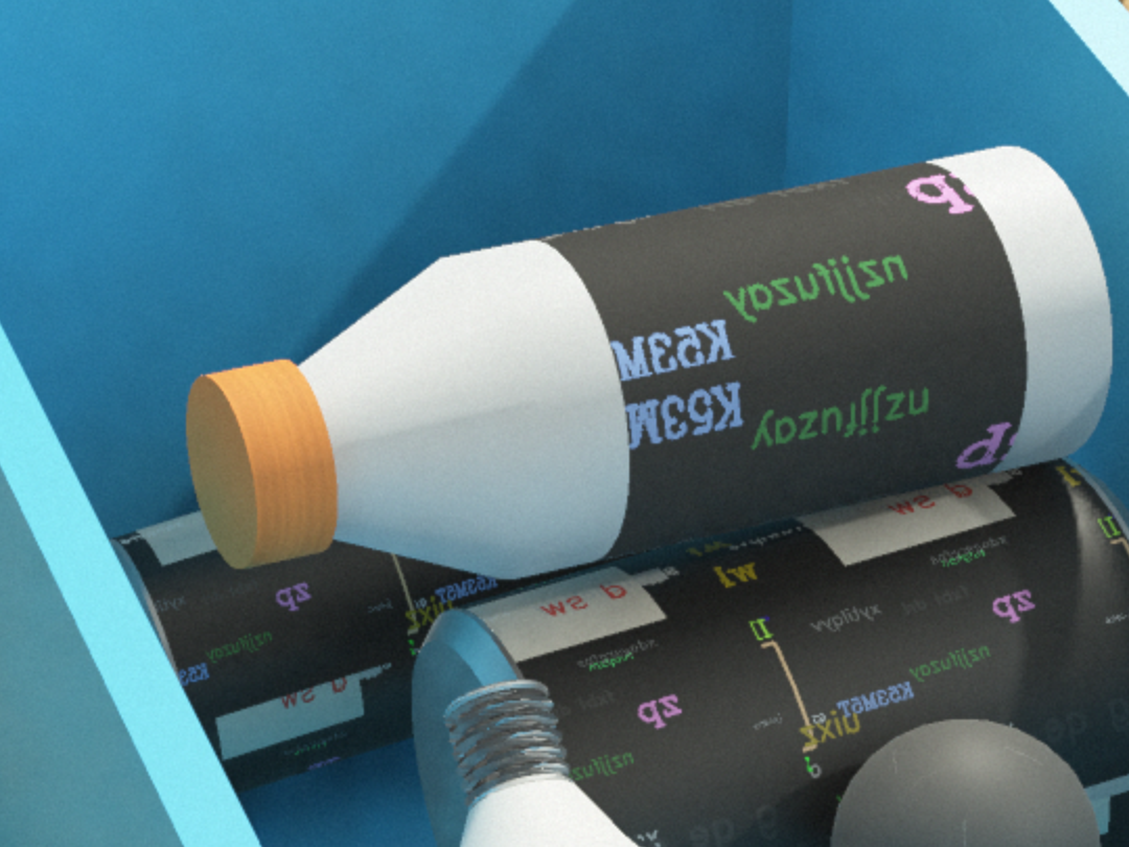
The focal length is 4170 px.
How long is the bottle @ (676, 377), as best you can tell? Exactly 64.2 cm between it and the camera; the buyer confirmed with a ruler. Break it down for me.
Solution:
Distance ≈ 64.2 cm (given)
Edge pixels: (192, 477), (1107, 289)
Apparent size = sqrt((1107 - 192)^2 + (477 - 289)^2) = 934 px
Physical size = distance * apparent size / focal length = 64.2 * 934 / 4170 = 14.4 cm
